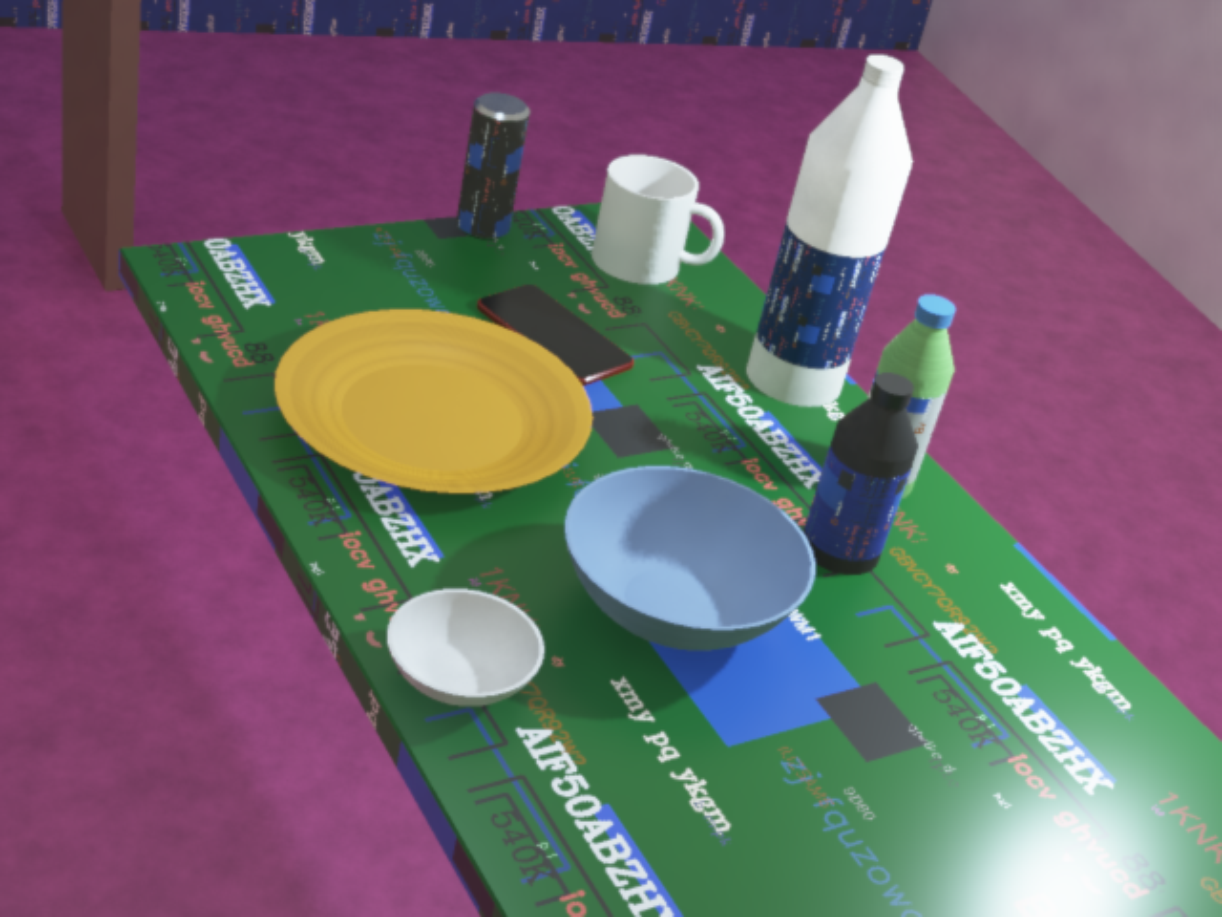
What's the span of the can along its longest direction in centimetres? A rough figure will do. 14 centimeters
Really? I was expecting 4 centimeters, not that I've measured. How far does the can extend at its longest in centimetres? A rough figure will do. 14 centimeters
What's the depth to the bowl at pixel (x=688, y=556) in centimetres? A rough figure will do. 137 centimeters
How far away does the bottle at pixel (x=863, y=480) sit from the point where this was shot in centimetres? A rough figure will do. 135 centimeters
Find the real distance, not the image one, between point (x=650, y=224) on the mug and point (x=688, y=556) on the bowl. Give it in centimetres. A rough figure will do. 43 centimeters
